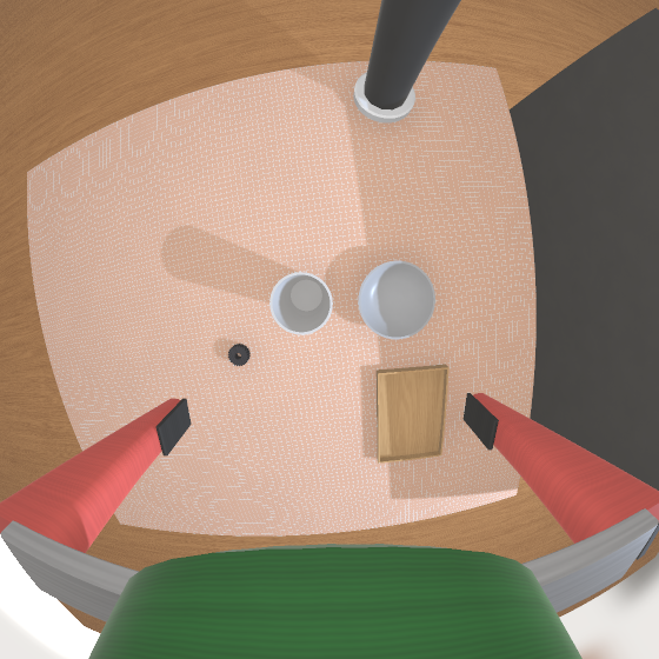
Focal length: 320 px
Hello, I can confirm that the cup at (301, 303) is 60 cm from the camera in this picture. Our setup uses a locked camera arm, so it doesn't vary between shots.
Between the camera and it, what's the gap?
60 cm
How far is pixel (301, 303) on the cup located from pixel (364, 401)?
23.9 cm
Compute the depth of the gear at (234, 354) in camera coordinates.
60.6 cm
